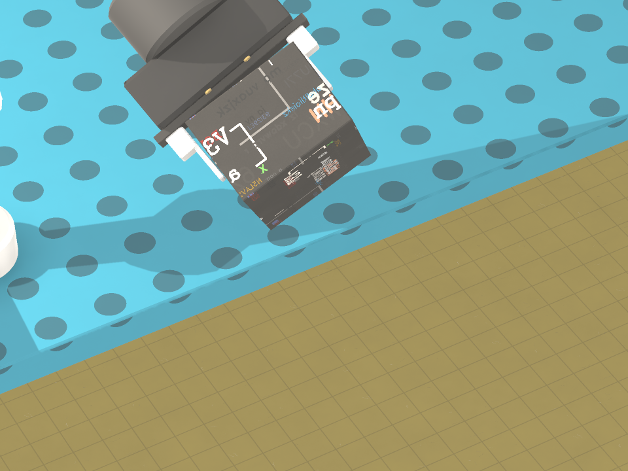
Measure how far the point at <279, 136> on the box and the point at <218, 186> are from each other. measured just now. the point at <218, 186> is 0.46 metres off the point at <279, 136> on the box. 0.46 metres
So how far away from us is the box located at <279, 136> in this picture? about 1.46 metres
